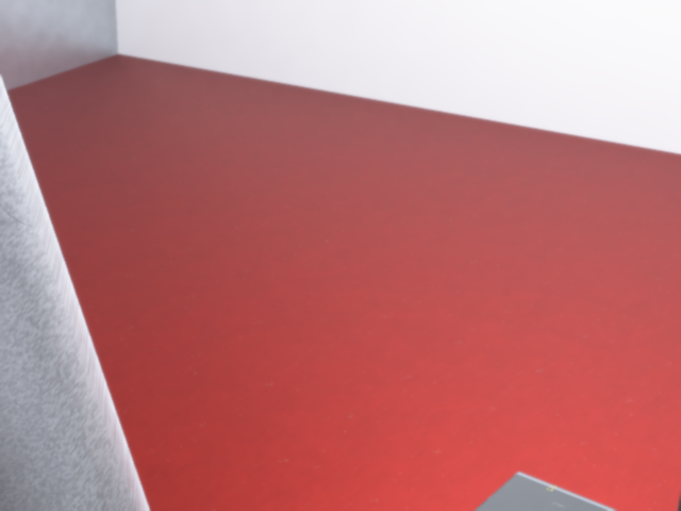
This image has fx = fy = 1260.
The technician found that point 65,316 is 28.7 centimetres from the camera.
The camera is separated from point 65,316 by 28.7 centimetres.
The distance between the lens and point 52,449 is 28.2 centimetres.
